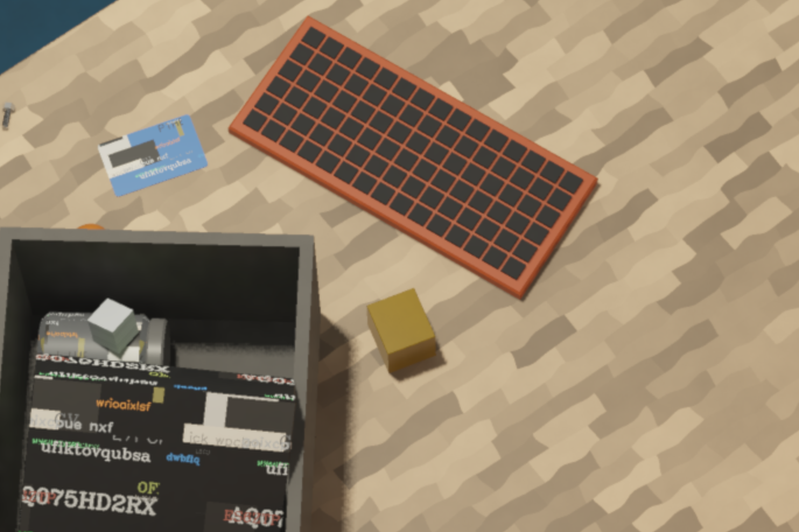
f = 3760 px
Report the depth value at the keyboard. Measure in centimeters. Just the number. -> 328
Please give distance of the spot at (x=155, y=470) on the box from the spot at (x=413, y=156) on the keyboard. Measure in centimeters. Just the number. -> 44
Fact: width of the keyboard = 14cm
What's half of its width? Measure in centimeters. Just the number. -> 7
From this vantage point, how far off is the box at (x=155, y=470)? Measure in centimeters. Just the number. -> 322
